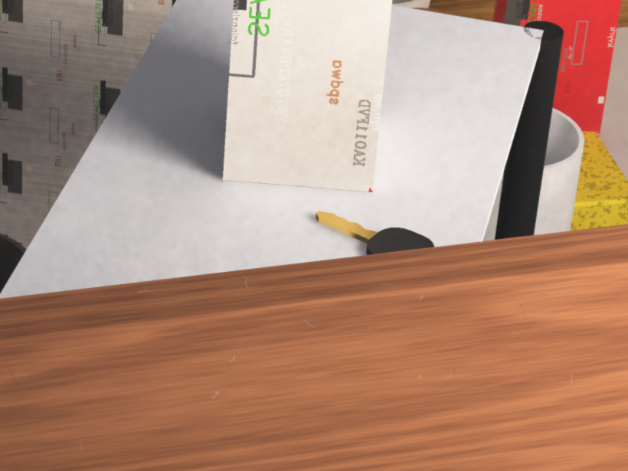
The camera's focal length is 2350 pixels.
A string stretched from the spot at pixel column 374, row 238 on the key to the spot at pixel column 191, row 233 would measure 77 mm.
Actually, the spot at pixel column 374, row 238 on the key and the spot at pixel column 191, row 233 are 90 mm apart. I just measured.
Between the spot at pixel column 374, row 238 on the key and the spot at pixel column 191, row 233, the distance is 90 mm.
